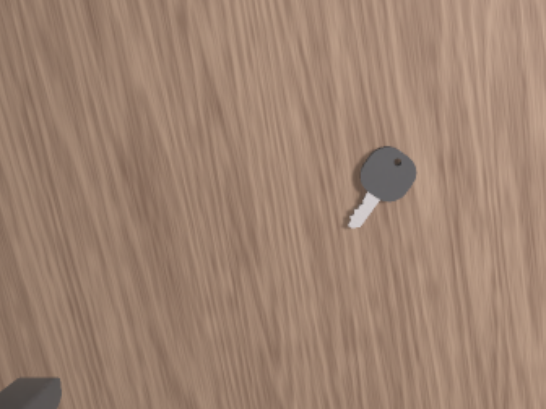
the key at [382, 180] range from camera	0.307 m
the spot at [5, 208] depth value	0.325 m
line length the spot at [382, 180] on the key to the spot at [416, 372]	0.112 m
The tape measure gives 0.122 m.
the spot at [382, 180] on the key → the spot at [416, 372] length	0.122 m
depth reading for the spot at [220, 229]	0.35 m
